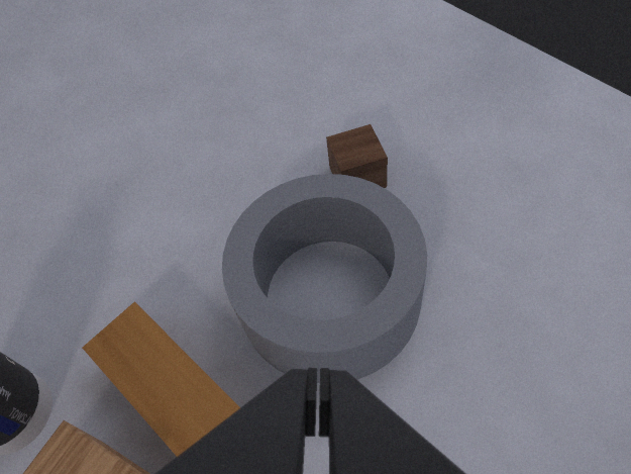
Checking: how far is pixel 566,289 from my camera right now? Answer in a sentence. The camera is separated from pixel 566,289 by 32.6 centimeters.
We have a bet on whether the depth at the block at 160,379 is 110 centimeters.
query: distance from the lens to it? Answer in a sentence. The distance from the camera to the block at 160,379 is 28.9 centimeters.
